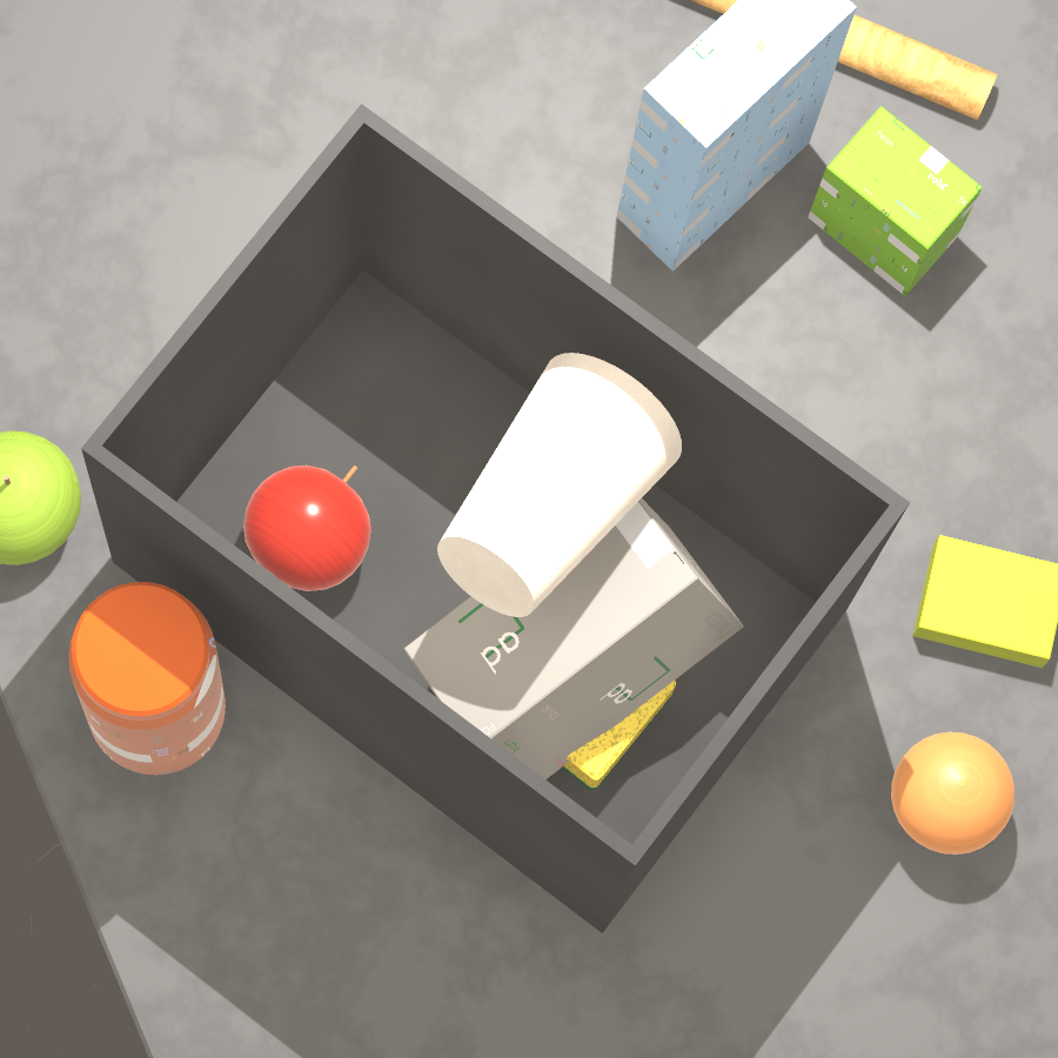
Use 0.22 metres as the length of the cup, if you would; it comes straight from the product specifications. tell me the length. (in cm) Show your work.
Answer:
Actual size = 22.0 cm (from the question)
So the length is 22.0 cm.
